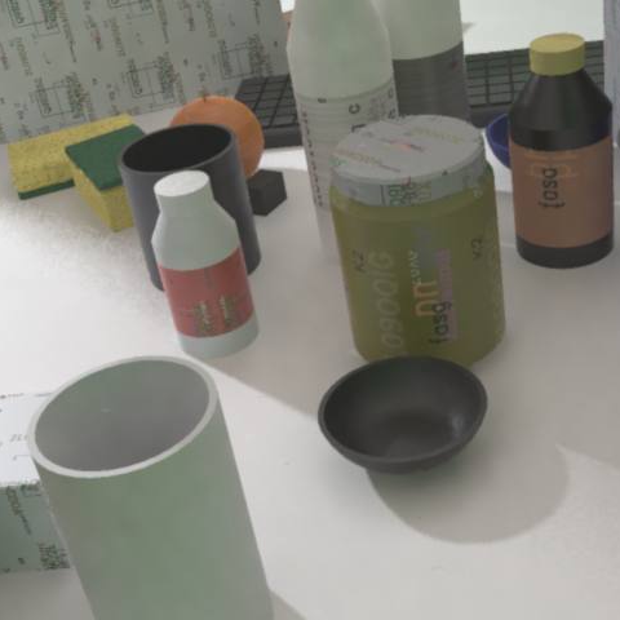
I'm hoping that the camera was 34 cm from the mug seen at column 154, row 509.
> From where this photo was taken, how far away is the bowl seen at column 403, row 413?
54 cm
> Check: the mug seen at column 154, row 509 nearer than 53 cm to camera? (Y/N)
Y
